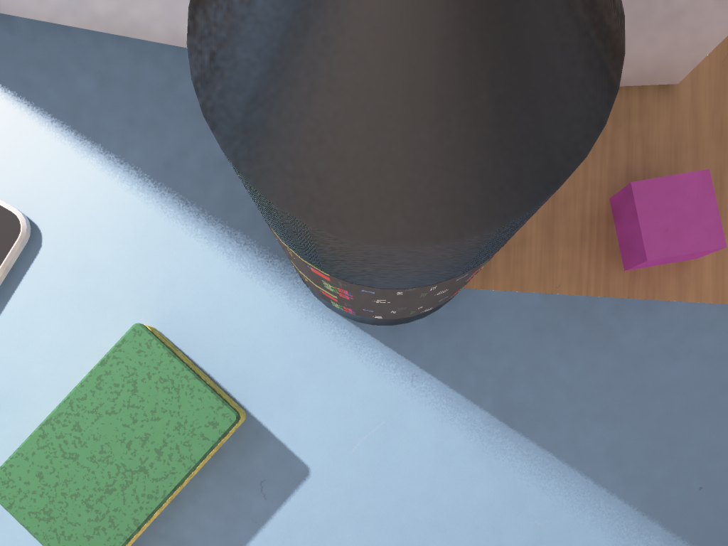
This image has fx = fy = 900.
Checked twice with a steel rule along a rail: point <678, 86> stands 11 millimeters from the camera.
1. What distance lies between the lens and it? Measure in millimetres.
That 11 millimeters doesn't fit this picture. I'd estimate 419 millimeters.
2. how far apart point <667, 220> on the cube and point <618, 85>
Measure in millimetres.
Approx. 213 millimeters.
